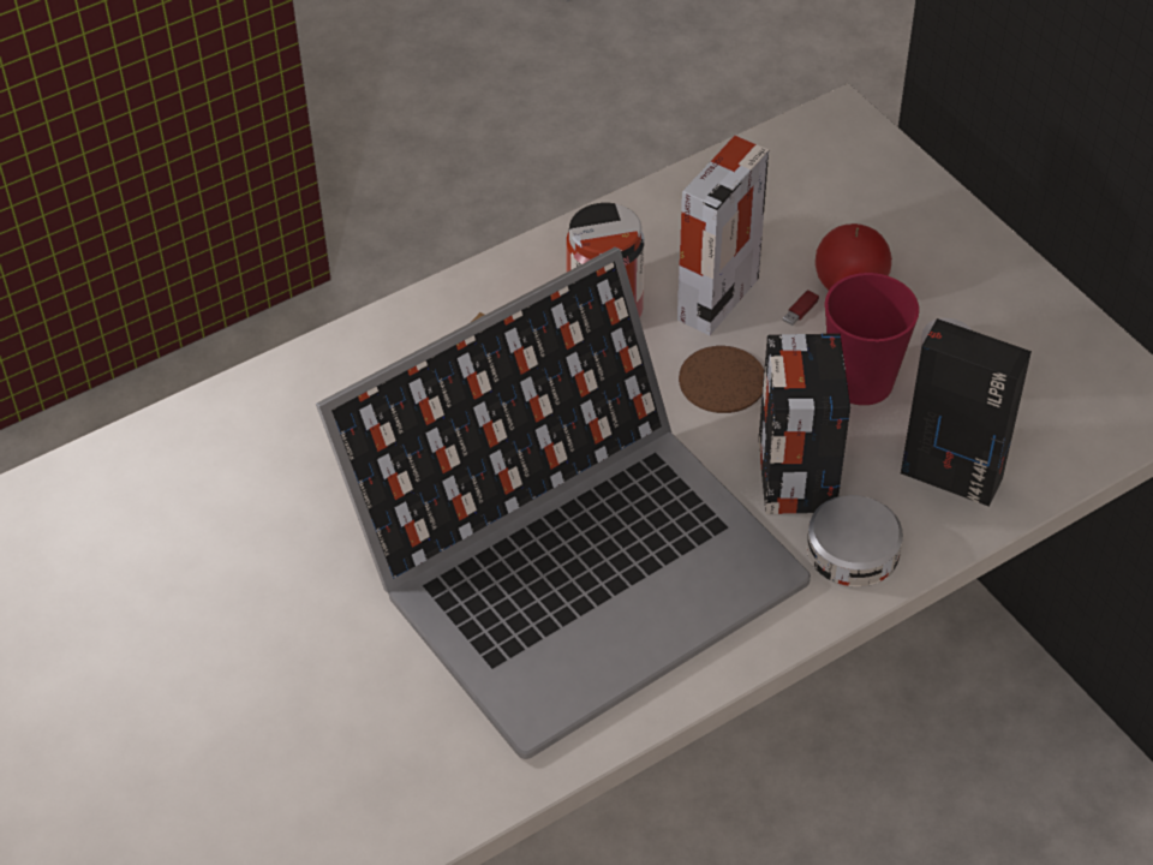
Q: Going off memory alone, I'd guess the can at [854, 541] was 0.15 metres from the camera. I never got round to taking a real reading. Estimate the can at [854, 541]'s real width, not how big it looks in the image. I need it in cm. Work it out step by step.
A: Depth ≈ 194.5 cm
Endpoints: (809, 532), (899, 550)
Apparent size = √((899 - 809)² + (550 - 532)²) = 92 px
Focal length ≈ 2160 px
True size = depth · apparent size / focal length = 194.5 · 92 / 2160 = 8.3 cm
